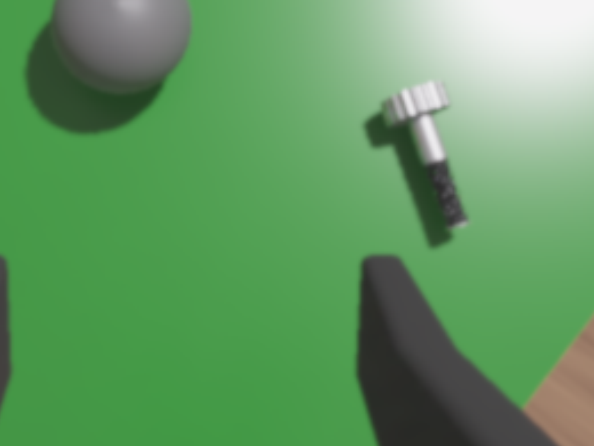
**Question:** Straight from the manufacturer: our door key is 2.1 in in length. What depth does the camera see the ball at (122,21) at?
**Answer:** 11.6 in

